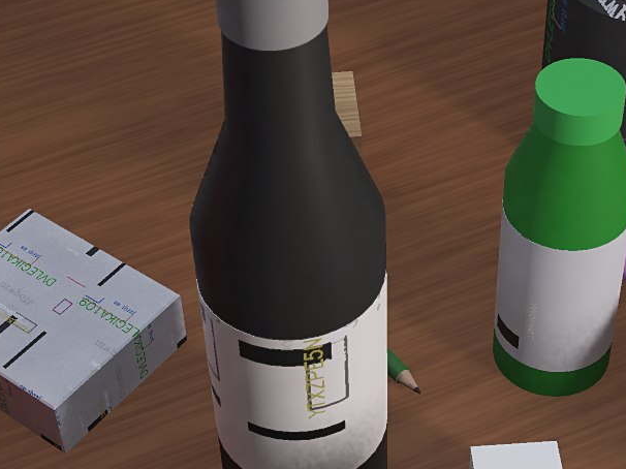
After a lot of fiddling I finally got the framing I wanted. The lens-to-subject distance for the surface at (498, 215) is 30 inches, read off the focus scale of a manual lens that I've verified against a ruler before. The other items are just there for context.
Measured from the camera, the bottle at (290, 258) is 20 inches away.
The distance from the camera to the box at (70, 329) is 27 inches.
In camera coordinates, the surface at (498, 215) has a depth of 30 inches.
